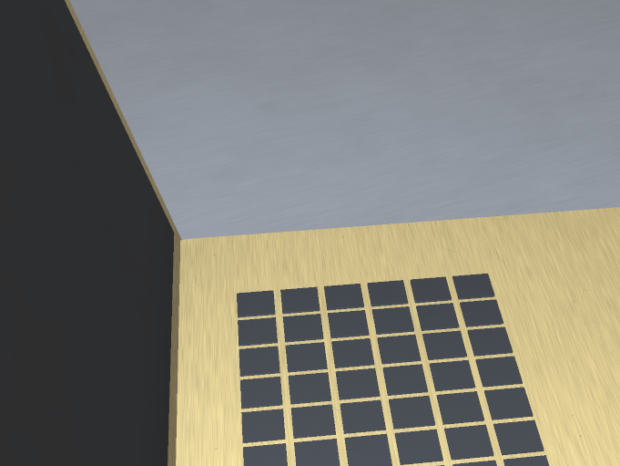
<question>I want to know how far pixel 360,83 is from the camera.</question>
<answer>72.4 centimetres</answer>
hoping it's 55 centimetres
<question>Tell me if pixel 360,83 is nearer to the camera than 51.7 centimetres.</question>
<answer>no</answer>
